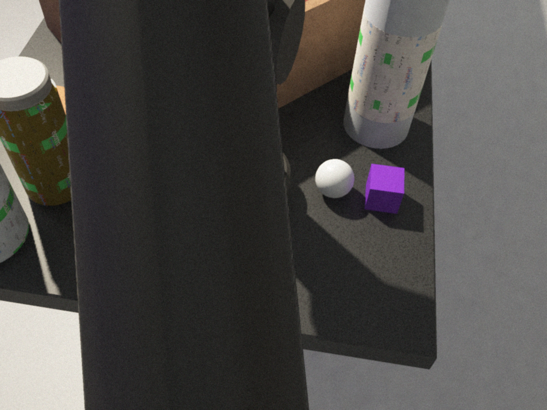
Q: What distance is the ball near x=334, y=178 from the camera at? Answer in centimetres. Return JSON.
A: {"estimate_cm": 57.9}
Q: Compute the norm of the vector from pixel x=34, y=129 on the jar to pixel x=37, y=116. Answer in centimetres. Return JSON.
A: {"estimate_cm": 1.5}
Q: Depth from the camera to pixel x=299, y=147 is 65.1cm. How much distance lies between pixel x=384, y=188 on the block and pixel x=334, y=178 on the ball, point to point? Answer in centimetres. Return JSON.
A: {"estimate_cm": 5}
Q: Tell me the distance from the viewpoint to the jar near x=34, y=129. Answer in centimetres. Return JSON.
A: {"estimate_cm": 50.2}
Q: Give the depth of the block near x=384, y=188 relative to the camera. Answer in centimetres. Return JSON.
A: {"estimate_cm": 57.5}
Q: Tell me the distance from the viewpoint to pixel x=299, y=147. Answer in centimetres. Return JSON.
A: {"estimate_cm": 65.1}
